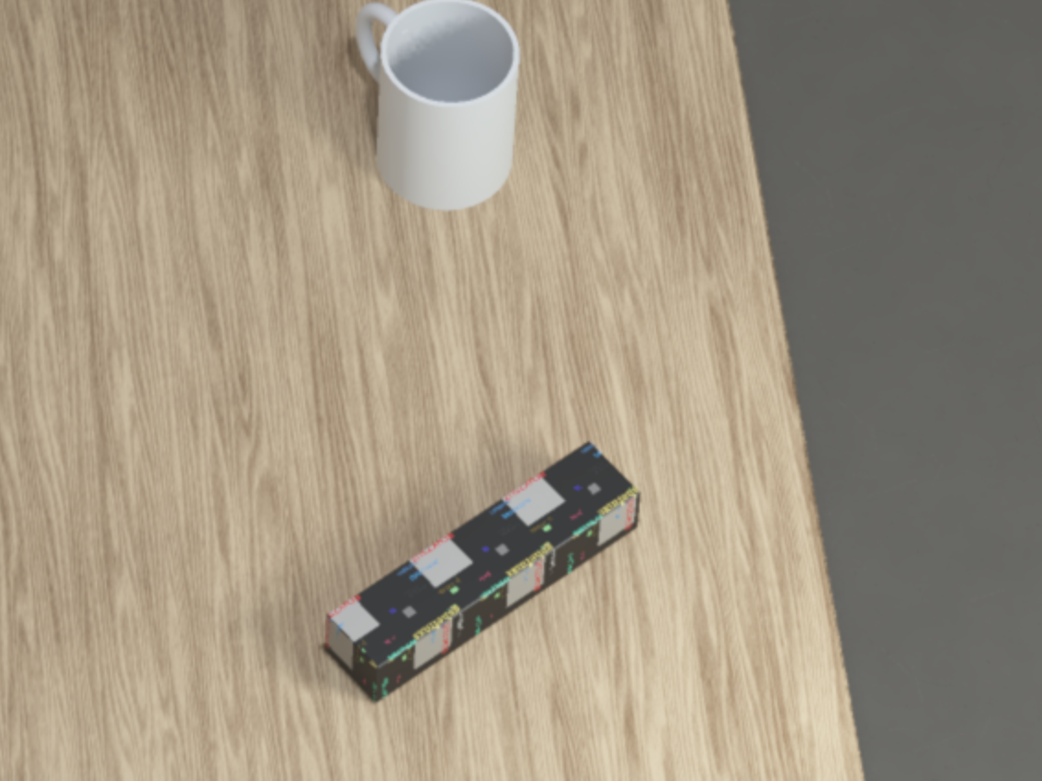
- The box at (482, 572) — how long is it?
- 20 cm.
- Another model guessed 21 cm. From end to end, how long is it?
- 20 cm.
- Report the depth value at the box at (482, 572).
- 415 cm.
